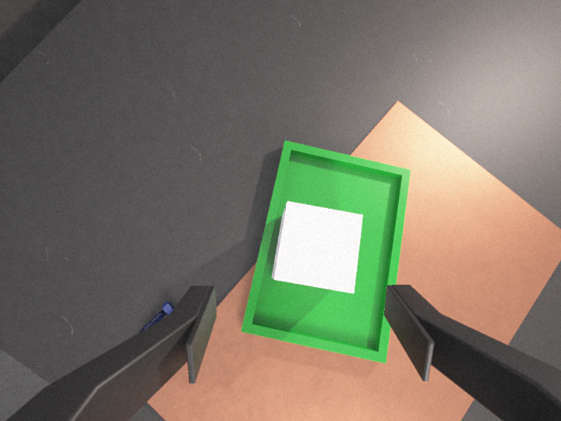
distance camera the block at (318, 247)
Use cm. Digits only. 21.2
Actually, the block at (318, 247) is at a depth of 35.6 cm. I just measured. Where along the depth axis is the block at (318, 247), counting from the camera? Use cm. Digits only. 35.6
